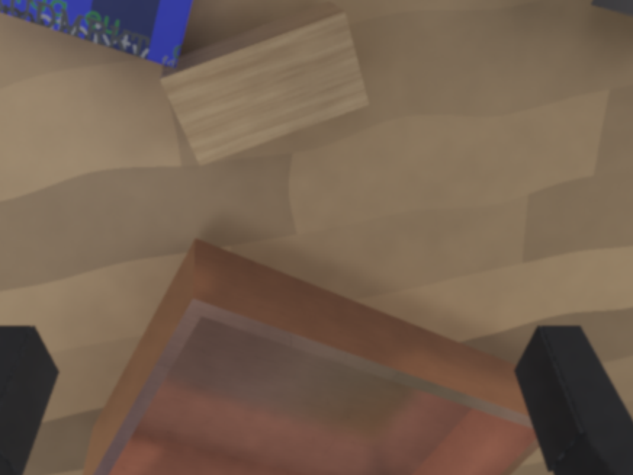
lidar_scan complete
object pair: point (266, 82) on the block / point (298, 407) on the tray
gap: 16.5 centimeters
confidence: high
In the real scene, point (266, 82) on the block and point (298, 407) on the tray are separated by 16.5 centimeters, point to point.
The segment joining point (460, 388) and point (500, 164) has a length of 9.3 centimeters.
